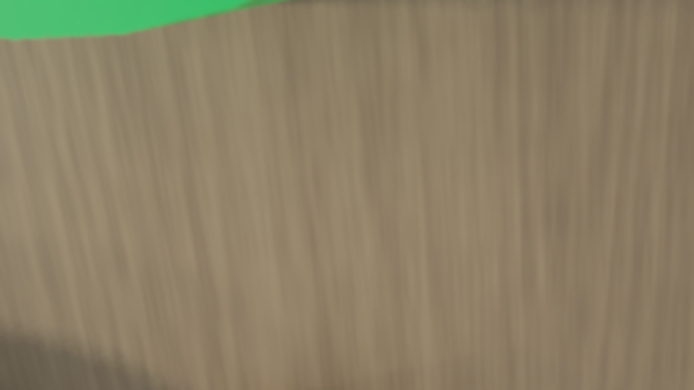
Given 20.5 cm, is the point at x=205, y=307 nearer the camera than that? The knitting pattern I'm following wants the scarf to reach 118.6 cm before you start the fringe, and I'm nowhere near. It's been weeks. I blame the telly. Yes.
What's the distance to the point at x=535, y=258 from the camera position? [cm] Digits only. 15.8
